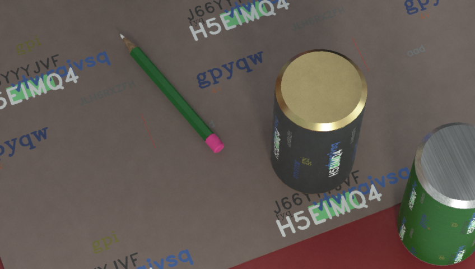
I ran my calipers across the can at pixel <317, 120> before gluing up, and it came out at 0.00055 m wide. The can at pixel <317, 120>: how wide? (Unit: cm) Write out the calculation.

0.00055 m can't be right, so I'll go by the picture.
Distance from the camera ≈ 105.8 cm
Edges: (273, 116), (360, 126)
Size in pixels = sqrt((360 - 273)^2 + (126 - 116)^2) = 88 px
Focal length ≈ 1460 px
True size = distance from the camera * size in pixels / focal length = 105.8 * 88 / 1460 = 6.4 cm
